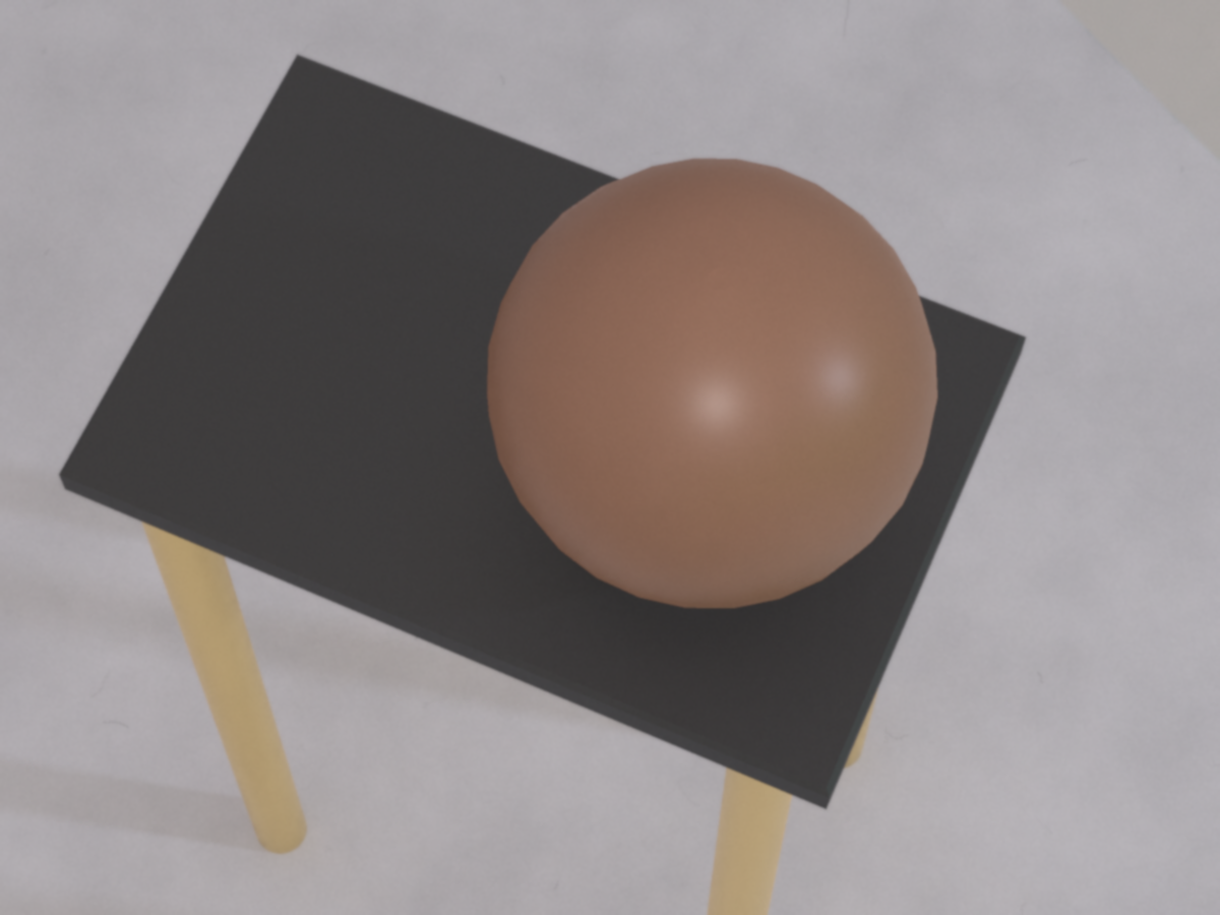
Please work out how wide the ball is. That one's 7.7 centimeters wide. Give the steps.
Real size = 7.7 cm (as stated)
There's nothing to calculate: the width is 7.7 cm.
